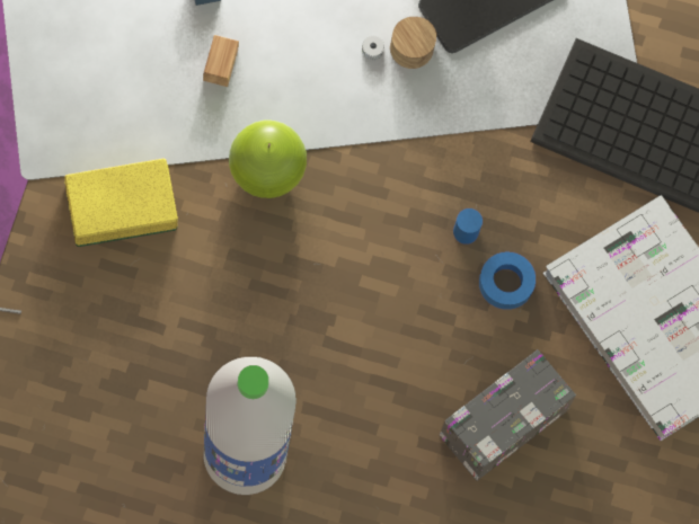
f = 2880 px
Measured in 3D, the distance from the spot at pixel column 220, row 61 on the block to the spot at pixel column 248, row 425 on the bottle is 0.52 m.
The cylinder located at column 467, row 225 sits 3.08 m from the camera.
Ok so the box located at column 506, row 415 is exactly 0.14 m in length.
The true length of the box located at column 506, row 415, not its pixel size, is 0.14 m.
